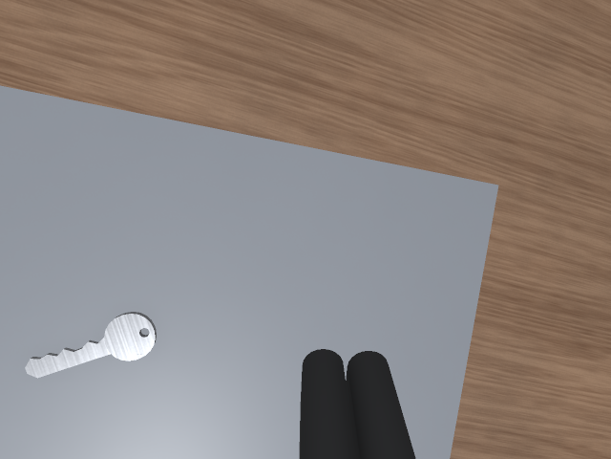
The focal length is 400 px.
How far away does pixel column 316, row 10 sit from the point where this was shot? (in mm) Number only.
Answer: 177
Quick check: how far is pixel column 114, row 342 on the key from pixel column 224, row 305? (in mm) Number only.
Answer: 48
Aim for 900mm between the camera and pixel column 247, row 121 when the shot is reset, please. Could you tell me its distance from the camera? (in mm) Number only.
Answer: 174
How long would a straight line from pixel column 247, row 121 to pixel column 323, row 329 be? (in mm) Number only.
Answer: 100
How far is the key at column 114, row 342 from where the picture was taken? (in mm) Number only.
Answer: 167
